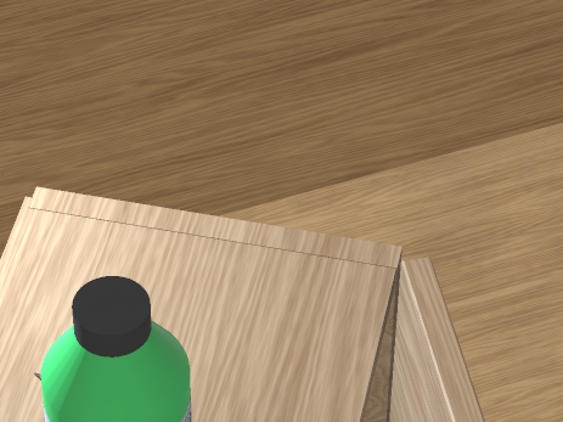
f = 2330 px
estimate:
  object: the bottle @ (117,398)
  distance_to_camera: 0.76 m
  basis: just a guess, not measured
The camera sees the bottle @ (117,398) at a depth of 0.894 m.
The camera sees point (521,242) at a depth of 1.74 m.
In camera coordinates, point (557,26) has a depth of 3.029 m.
